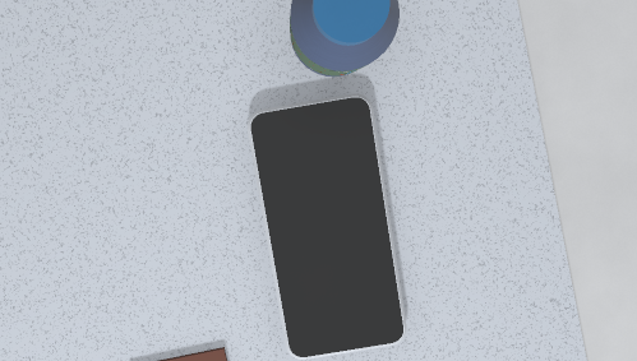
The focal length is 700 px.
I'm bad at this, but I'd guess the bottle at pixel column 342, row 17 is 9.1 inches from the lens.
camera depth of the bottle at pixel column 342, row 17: 10.9 inches.
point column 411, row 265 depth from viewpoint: 15.7 inches.
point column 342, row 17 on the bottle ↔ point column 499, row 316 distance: 8.4 inches.
